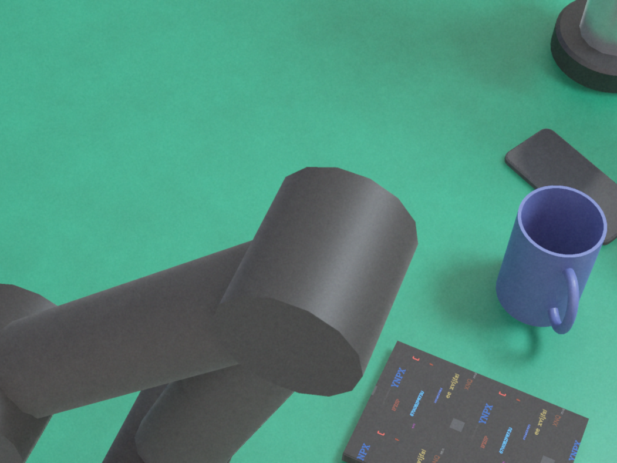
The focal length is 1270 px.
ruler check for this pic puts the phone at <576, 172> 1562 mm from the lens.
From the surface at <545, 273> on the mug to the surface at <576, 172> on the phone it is 250 mm.
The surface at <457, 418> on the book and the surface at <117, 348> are 547 mm apart.
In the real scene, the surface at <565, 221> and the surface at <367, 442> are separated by 339 mm, point to point.
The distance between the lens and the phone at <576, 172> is 1562 mm.
